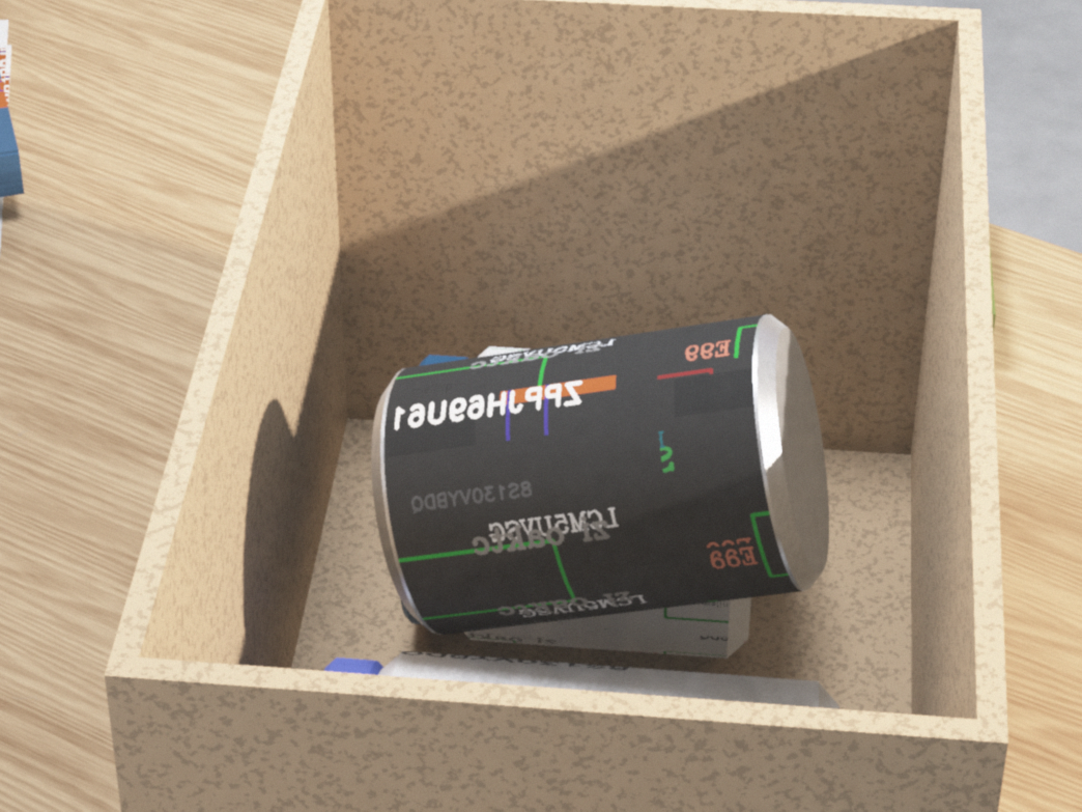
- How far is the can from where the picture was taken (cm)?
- It's about 76.7cm away.
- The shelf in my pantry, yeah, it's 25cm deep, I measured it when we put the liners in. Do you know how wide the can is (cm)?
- 7.3cm or so.
